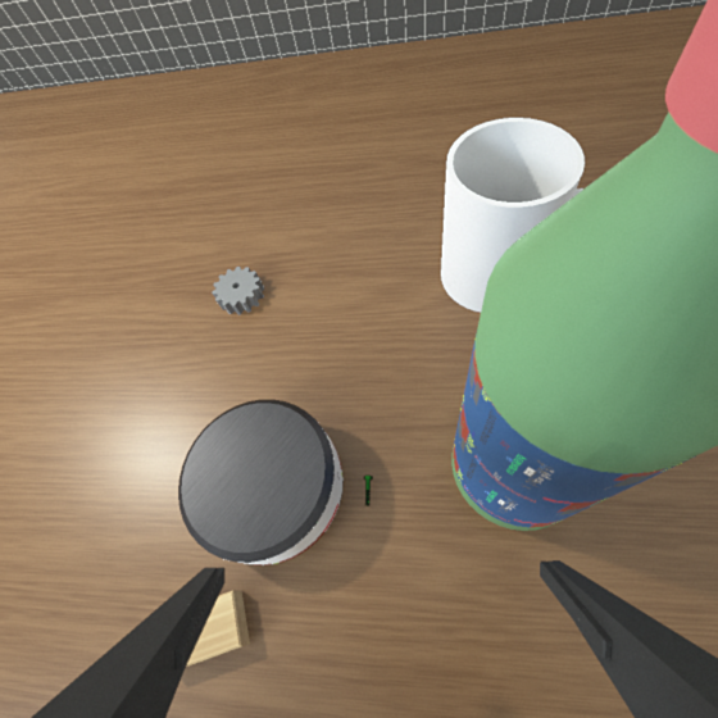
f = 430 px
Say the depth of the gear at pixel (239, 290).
approximately 312 mm
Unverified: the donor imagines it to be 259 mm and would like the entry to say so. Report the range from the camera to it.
approximately 312 mm
